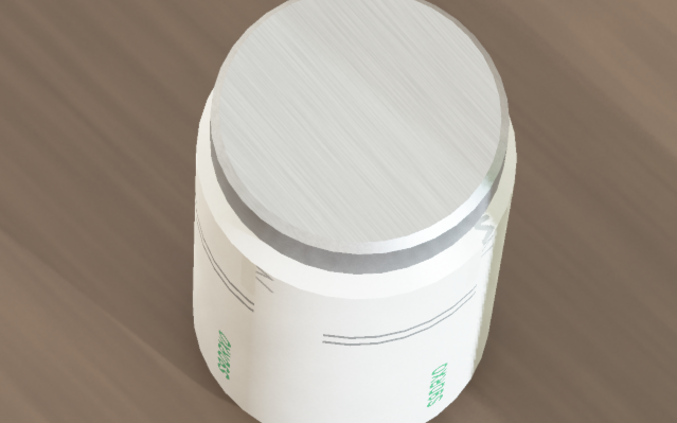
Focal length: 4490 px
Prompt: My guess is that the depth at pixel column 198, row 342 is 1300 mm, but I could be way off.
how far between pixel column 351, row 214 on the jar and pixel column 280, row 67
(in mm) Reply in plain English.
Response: Straight-line distance, pixel column 351, row 214 on the jar to pixel column 280, row 67: 40 mm.

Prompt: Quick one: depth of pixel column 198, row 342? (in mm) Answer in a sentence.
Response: Pixel column 198, row 342 has a depth from the camera of 1106 mm.

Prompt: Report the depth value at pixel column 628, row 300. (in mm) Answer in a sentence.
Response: The distance between the lens and pixel column 628, row 300 is 1122 mm.

